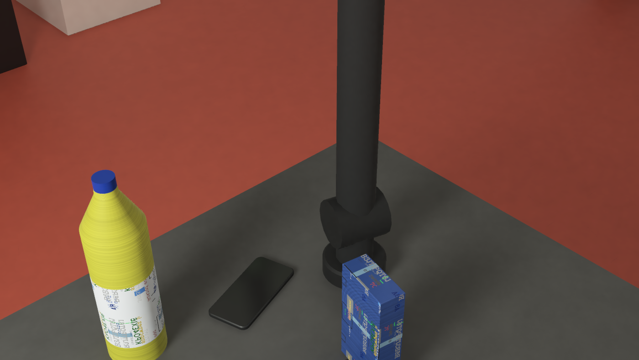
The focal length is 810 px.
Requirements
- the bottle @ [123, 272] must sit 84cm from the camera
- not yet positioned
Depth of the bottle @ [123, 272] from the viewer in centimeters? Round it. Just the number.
107
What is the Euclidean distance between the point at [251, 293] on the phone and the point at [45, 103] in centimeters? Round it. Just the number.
194
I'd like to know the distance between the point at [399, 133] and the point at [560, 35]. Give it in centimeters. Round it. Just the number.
102
